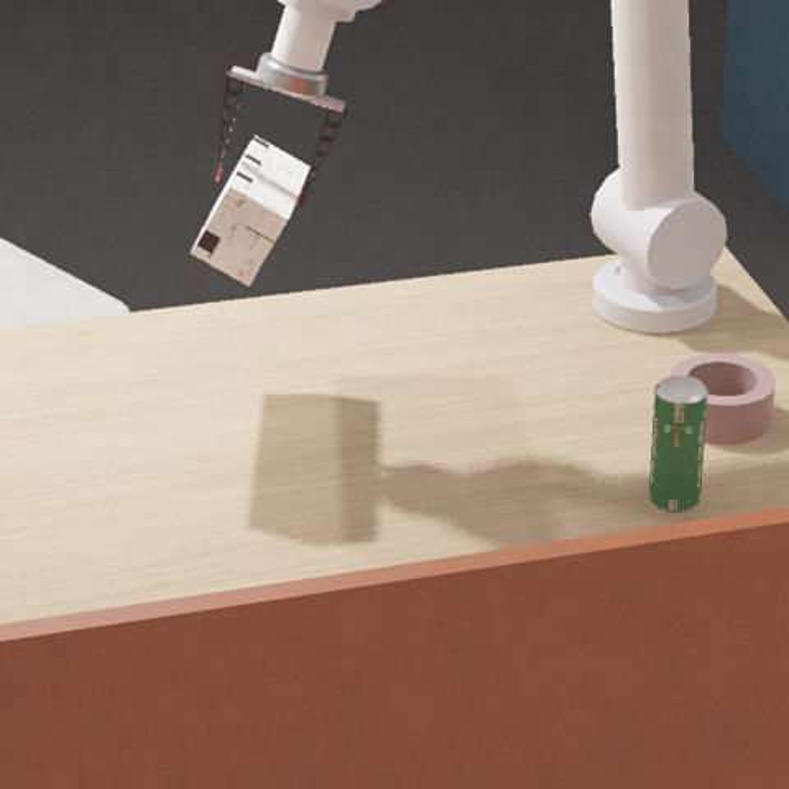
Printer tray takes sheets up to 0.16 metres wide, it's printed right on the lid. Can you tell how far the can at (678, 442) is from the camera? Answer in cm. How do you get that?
Actual size: about 5.1 cm
Edges: (651, 442), (702, 445)
Size in the image = sqrt((702 - 651)^2 + (445 - 442)^2) = 51 px
Focal length: about 2700 px
Distance from the camera = focal length * actual size / size in the image = 2700 * 5.1 / 51 = 270.0 cm
